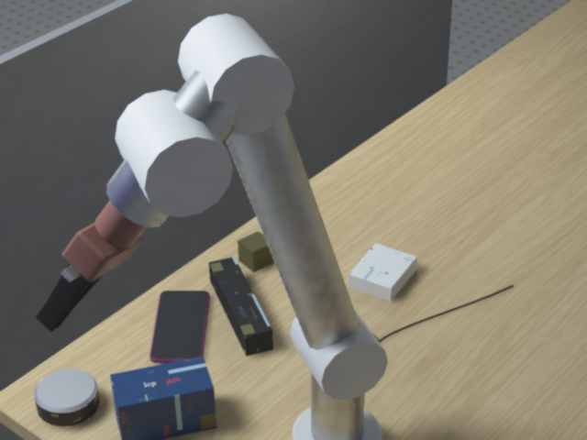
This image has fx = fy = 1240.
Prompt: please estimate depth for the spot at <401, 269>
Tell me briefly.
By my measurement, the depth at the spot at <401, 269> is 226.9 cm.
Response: According to the information above, 226.9 cm.

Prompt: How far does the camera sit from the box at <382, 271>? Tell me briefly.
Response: The camera is 226.5 cm from the box at <382, 271>.

